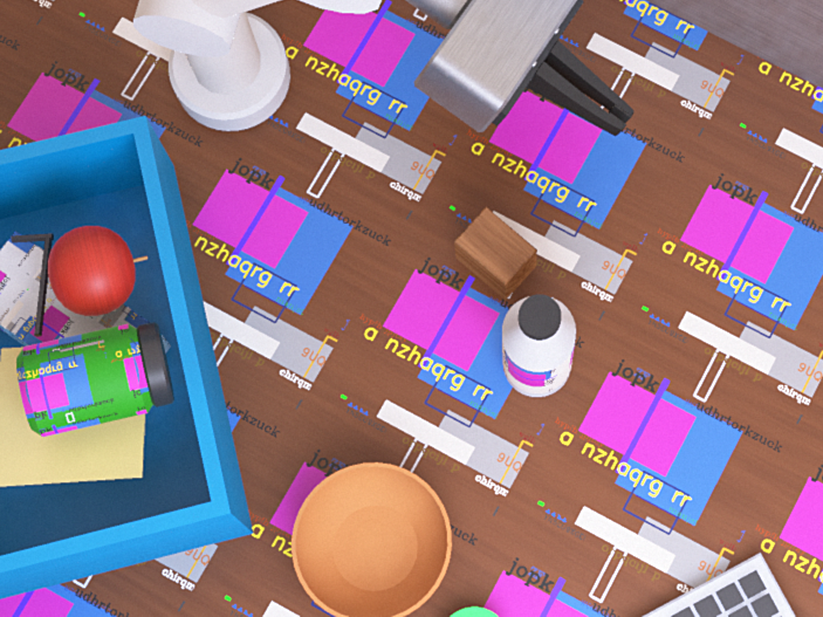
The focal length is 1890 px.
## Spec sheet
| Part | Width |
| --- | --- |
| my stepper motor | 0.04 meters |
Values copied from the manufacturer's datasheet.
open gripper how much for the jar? Approximately 0.06 meters.
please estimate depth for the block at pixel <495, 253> Roughly 1.43 meters from the viewpoint.
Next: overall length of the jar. 0.1 meters, roughly.
